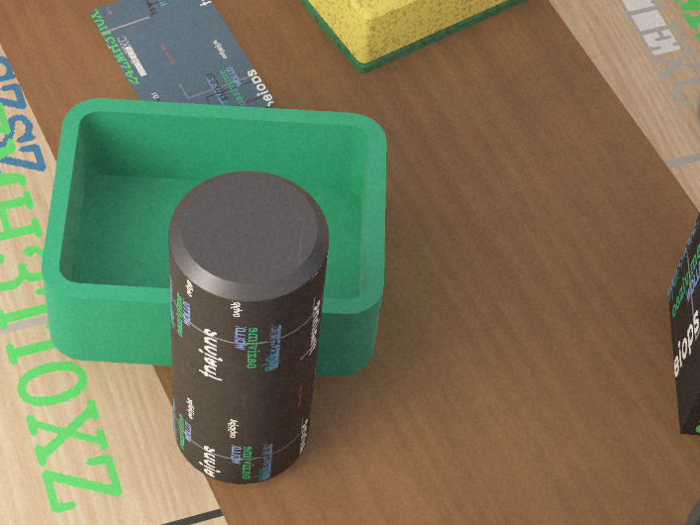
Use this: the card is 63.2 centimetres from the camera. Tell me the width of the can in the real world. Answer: The true width of the can is 4.1 centimetres.
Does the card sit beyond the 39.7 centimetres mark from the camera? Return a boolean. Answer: true
